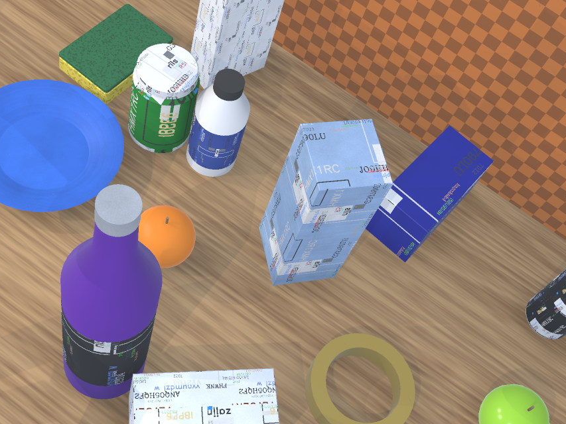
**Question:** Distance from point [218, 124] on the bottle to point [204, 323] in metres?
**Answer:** 0.2 m

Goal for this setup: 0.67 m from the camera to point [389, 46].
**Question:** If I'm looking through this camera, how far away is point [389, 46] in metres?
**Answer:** 1.38 m

